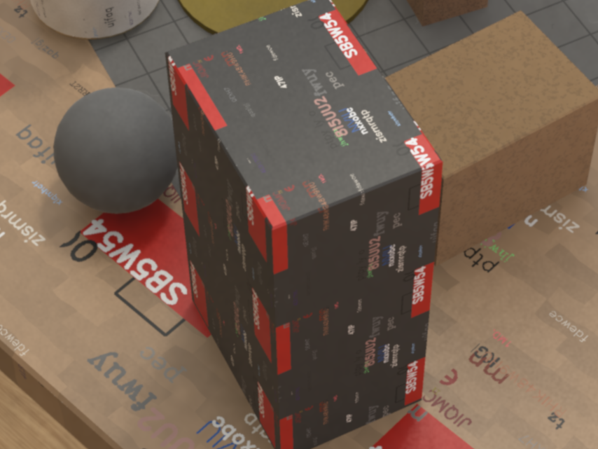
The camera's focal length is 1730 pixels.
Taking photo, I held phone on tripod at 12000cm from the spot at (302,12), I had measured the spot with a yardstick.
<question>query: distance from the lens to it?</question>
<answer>12000cm can't be right. It looks like about 64.3cm.</answer>
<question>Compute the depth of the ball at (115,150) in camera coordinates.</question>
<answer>about 75.1cm</answer>
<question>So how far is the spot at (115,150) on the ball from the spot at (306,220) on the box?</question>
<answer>about 18.3cm</answer>
